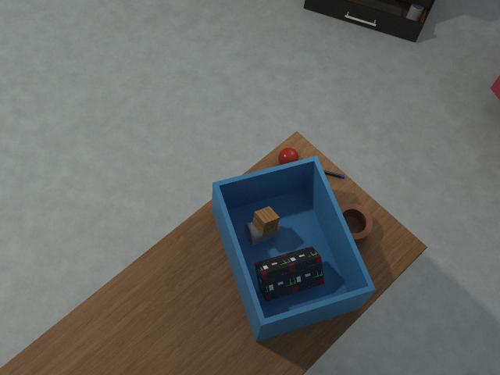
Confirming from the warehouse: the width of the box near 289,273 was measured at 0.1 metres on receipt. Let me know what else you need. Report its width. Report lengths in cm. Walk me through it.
Real span ≈ 10.0 cm (given)
There's nothing to calculate: the width is 10.0 cm.
